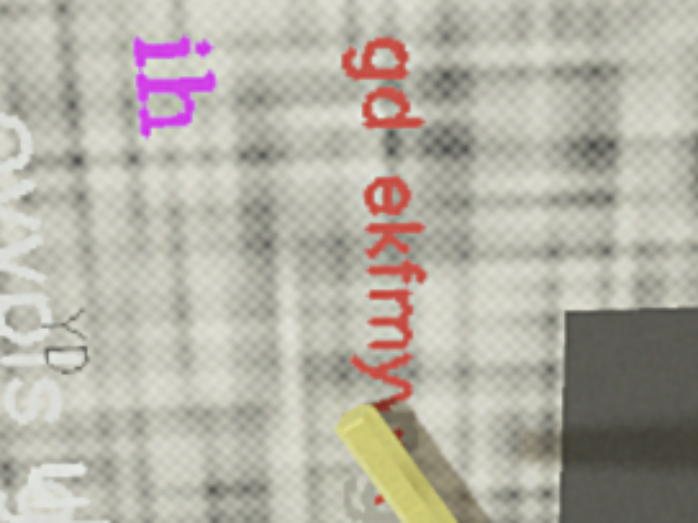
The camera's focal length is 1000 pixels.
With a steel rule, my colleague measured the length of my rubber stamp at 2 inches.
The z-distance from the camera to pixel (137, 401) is 5.9 inches.
